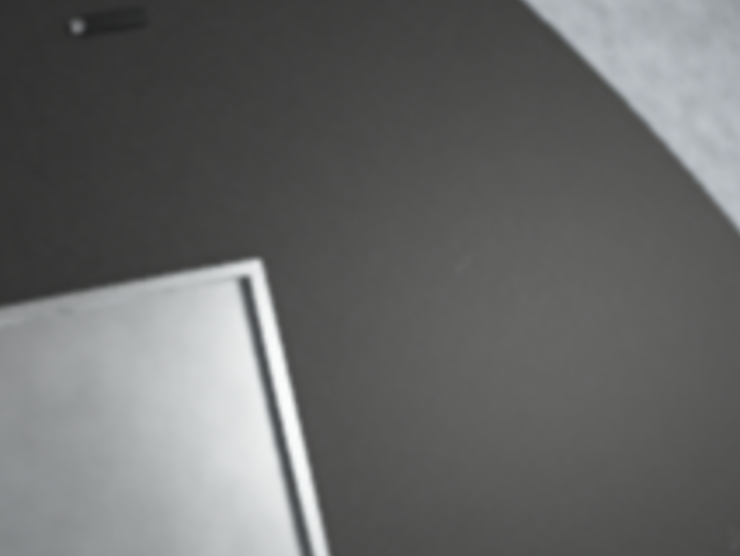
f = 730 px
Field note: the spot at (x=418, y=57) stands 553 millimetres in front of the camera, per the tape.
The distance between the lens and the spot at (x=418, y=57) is 553 millimetres.
